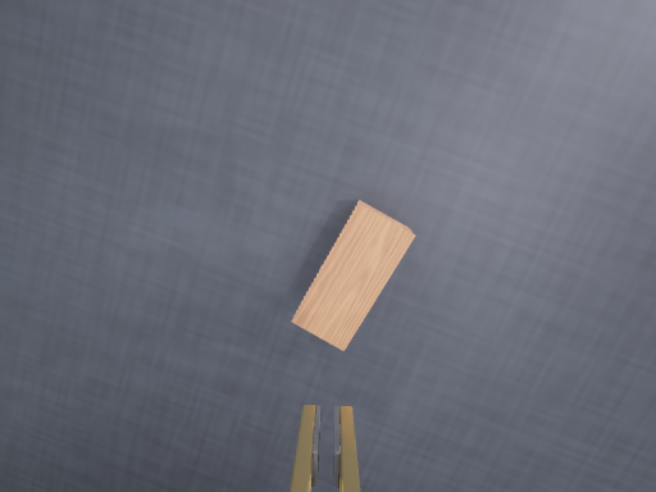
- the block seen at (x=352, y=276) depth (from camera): 19.6 centimetres
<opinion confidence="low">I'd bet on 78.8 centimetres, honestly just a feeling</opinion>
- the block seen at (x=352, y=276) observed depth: 19.6 centimetres
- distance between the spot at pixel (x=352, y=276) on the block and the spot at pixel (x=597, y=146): 15.5 centimetres
